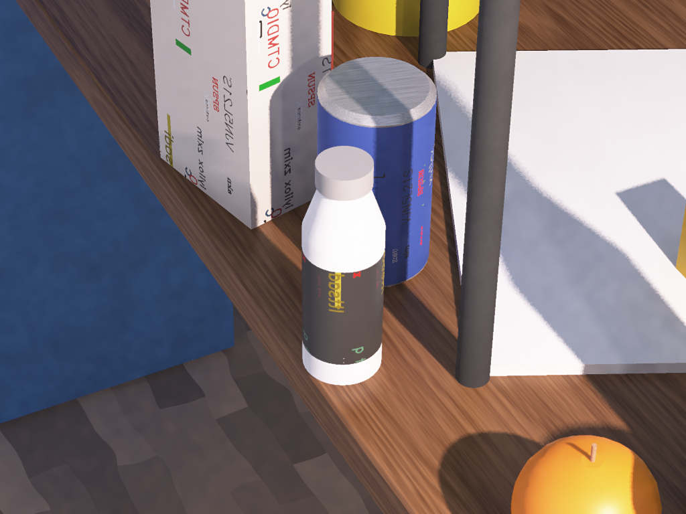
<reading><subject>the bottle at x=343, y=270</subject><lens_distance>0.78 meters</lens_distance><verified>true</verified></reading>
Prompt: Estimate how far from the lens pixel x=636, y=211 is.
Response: 0.91 meters

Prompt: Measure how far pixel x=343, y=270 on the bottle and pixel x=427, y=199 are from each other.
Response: 0.09 meters

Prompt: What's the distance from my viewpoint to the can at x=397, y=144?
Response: 0.818 meters

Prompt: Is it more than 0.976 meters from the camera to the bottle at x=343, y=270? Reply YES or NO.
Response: NO

